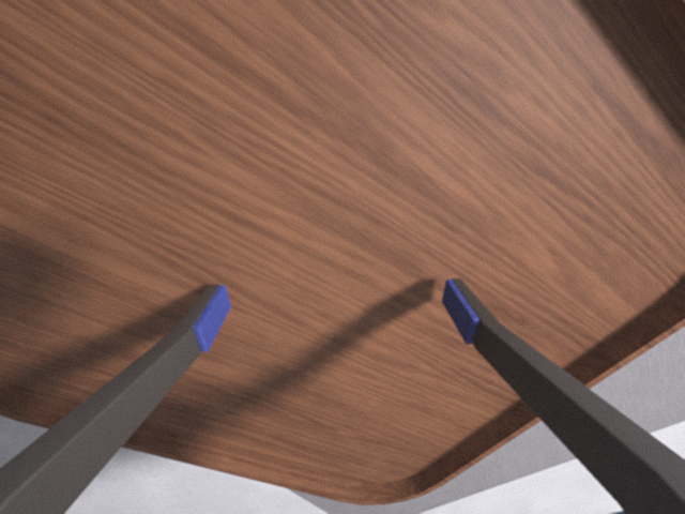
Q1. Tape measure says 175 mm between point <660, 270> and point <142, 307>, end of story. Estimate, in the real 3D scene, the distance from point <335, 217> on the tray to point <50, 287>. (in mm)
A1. 90 mm

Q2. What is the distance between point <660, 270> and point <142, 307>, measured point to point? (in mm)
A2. 175 mm

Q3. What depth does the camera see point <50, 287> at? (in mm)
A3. 82 mm

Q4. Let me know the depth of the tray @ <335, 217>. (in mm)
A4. 77 mm

